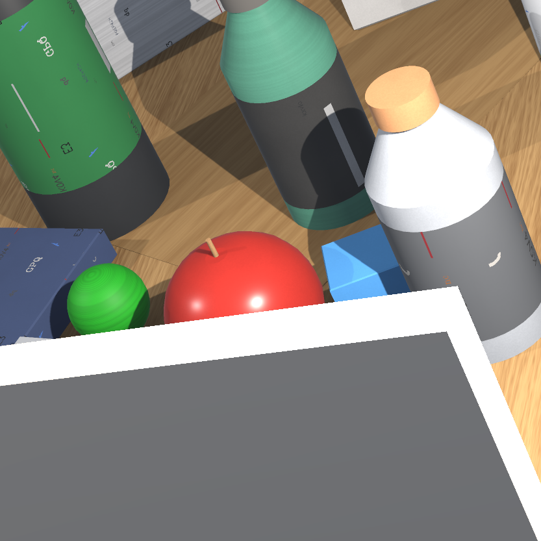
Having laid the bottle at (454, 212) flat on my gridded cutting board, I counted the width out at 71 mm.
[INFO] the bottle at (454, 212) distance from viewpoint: 962 mm
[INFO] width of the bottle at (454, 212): 71 mm
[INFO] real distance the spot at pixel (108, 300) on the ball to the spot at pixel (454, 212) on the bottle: 264 mm
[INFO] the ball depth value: 1124 mm
